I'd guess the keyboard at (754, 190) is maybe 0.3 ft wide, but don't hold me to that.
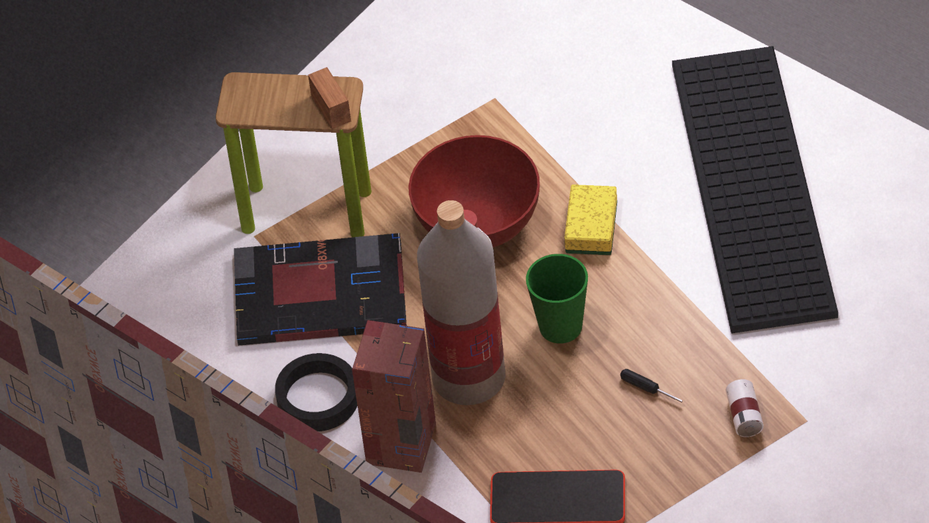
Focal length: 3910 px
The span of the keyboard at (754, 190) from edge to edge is 0.4 ft.
